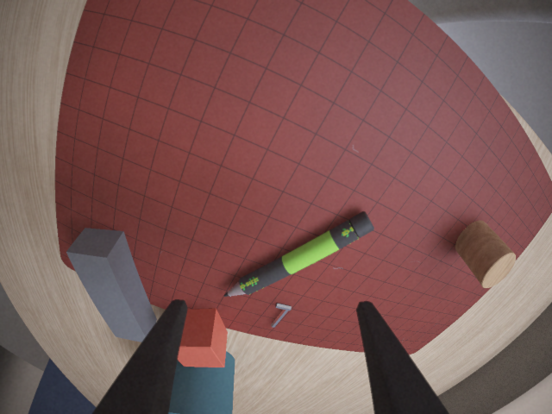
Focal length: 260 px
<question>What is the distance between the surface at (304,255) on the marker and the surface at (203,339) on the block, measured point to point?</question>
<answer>Around 105 mm.</answer>
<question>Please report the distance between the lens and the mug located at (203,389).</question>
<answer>Around 200 mm.</answer>
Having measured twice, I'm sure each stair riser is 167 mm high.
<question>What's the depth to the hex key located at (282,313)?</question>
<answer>Around 206 mm.</answer>
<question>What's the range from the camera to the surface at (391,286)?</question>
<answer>Around 202 mm.</answer>
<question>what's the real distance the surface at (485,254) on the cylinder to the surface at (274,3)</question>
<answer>Around 208 mm.</answer>
